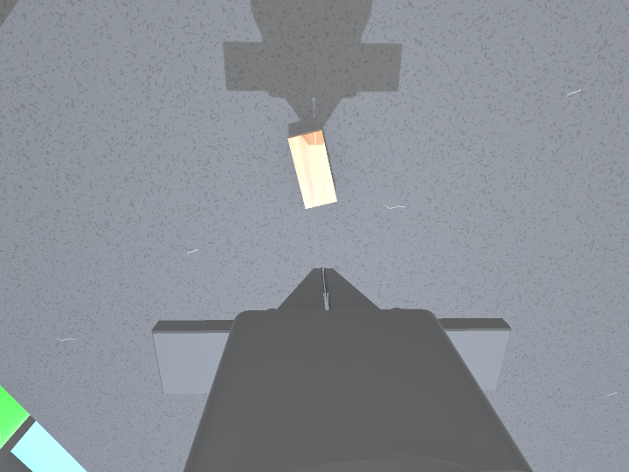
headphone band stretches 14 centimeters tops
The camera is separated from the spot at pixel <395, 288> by 27 centimeters.
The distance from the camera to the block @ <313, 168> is 22 centimeters.
